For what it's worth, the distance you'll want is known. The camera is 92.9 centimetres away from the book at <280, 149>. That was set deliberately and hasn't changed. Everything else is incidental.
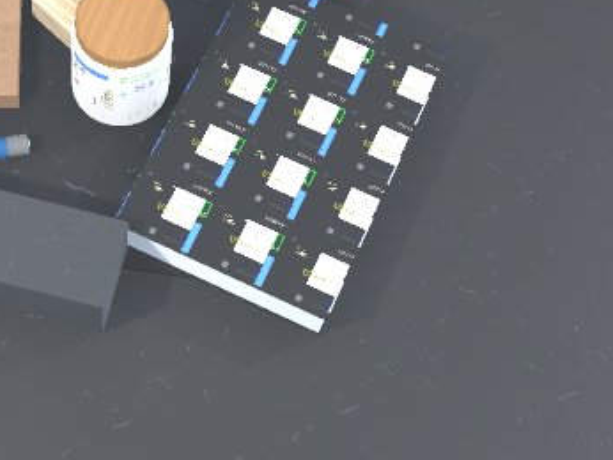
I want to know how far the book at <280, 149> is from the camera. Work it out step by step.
Depth ≈ 92.9 cm (given)
So the depth is 92.9 cm.
